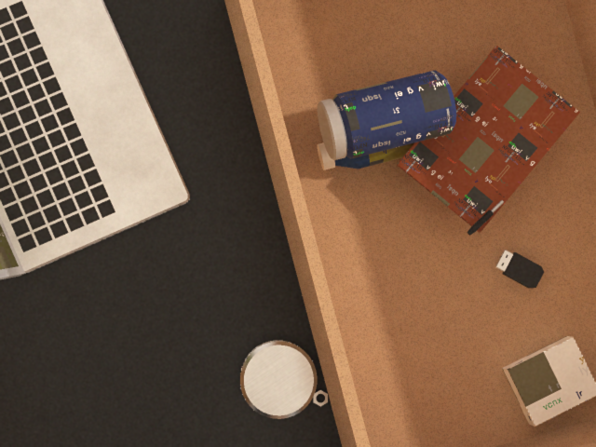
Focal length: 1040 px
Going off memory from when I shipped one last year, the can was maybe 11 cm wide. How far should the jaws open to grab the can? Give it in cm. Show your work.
Distance from the camera ≈ 113.9 cm
Edges: (251, 406), (305, 352)
Span in pixels = √((305 − 251)² + (406 − 352)²) = 76 px
Actual span = distance from the camera × span in pixels / focal length = 113.9 × 76 / 1040 = 8.3 cm
